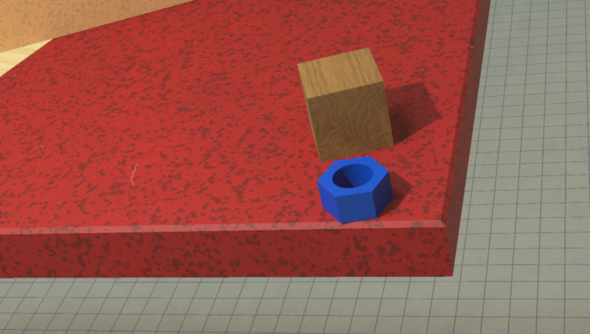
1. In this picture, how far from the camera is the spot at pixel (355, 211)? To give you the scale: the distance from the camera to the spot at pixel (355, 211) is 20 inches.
20 inches.
